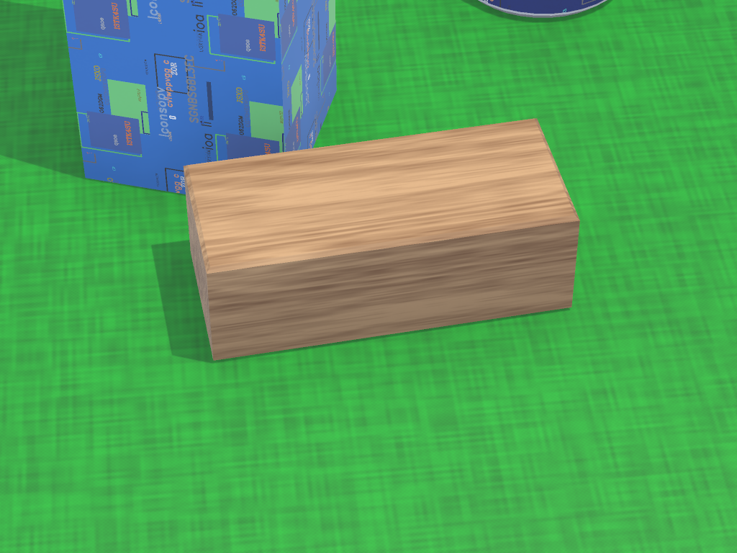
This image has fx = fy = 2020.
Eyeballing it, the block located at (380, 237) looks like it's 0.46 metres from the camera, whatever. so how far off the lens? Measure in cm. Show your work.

Actual size: about 12.8 cm
Edge pixels: (193, 263), (574, 207)
Size in pixels = sqrt((574 - 193)^2 + (263 - 207)^2) = 385 px
Depth = focal length * actual size / size in pixels = 2020 * 12.8 / 385 = 67.2 cm
